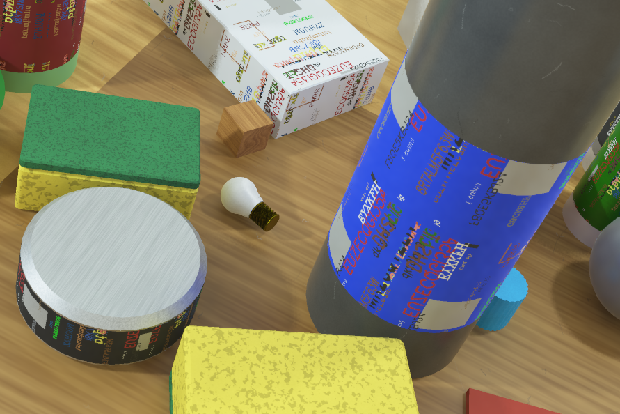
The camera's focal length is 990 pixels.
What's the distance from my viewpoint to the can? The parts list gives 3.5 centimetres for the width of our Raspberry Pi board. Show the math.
True size ≈ 8.1 cm
Edge pixels: (19, 258), (199, 294)
Apparent size = √((199 − 19)² + (294 − 258)²) = 184 px
Distance from the camera = focal length × true size / apparent size = 990 × 8.1 / 184 = 43.6 cm
